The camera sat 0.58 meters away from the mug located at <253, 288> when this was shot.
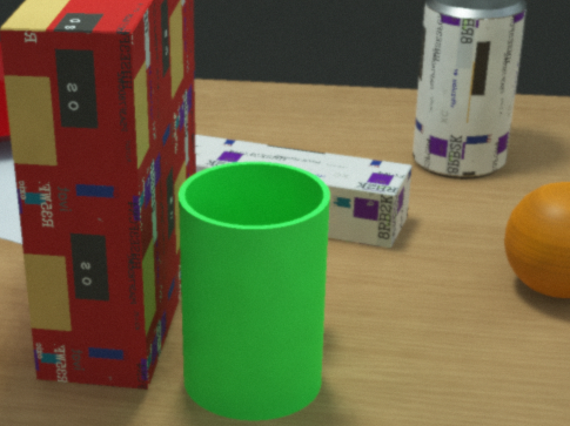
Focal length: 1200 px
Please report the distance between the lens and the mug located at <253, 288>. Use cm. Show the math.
Depth = 58.0 cm (your figure)
No estimate is needed, so the answer is 58.0 cm.
